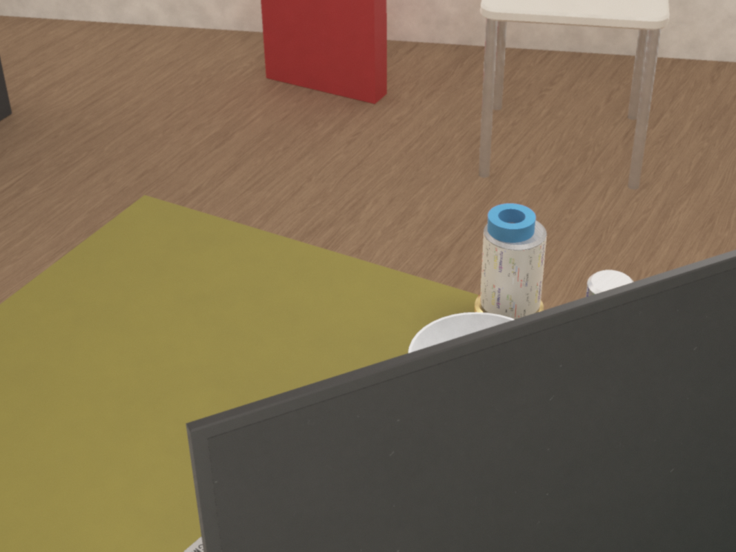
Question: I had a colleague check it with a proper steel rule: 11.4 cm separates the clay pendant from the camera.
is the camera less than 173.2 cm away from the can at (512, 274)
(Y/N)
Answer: Y

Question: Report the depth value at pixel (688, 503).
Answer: Around 89.3 cm

